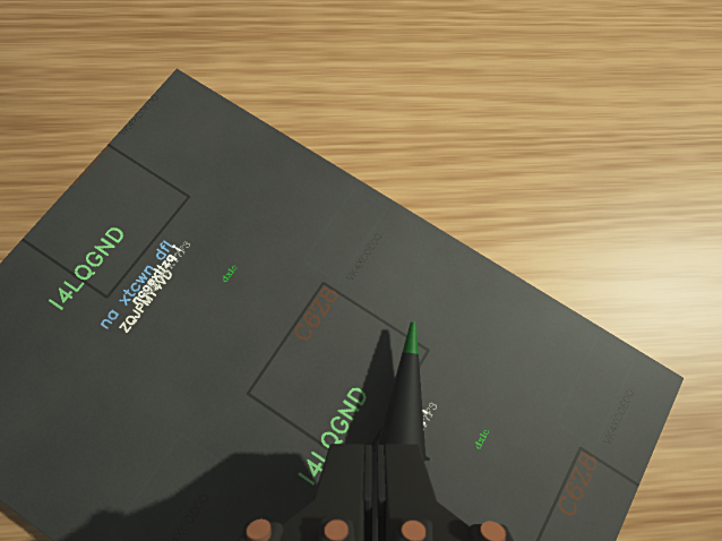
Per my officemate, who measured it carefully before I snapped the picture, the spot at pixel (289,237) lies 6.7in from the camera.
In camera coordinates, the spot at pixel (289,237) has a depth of 6.7in.
